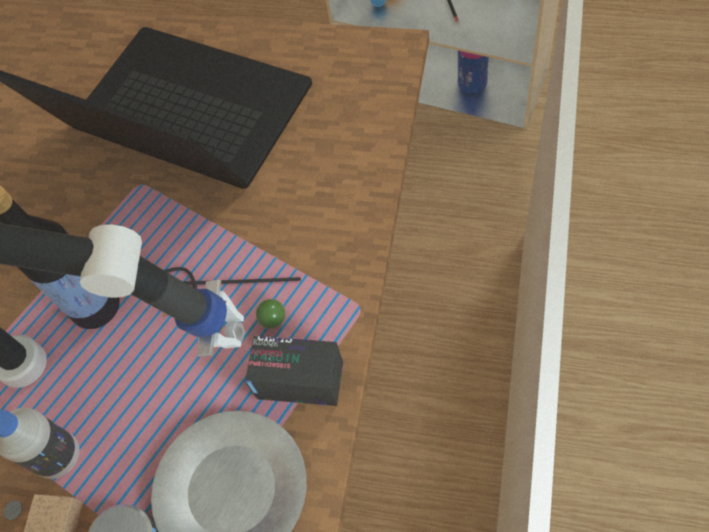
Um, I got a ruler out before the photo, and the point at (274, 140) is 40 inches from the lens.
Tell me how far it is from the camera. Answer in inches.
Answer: 40 inches.
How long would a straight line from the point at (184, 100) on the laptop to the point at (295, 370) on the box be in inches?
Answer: Roughly 17.6 inches.
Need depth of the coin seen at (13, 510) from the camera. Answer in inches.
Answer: Roughly 32.7 inches.
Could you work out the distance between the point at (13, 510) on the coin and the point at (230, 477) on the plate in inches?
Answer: Roughly 9.1 inches.
